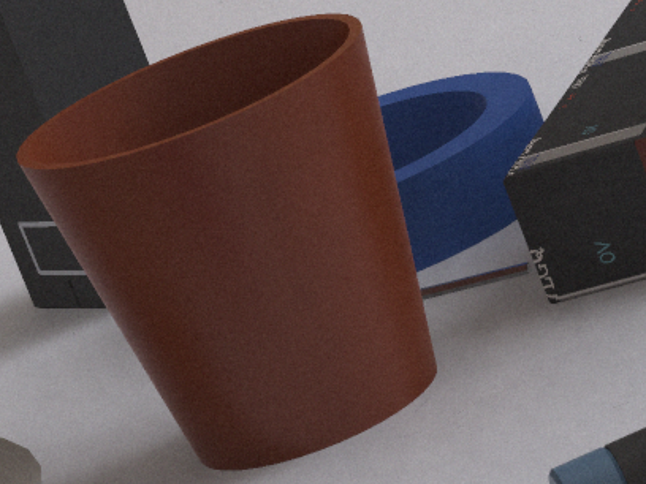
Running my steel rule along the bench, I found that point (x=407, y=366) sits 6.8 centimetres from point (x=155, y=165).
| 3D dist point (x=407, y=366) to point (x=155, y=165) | 6.8 centimetres |
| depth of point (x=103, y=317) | 109.6 centimetres |
